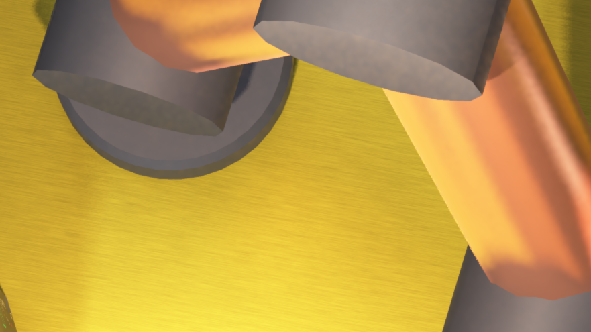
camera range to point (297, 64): 1.7 m.
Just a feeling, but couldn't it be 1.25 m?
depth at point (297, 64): 1.7 m.
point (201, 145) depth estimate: 1.66 m.
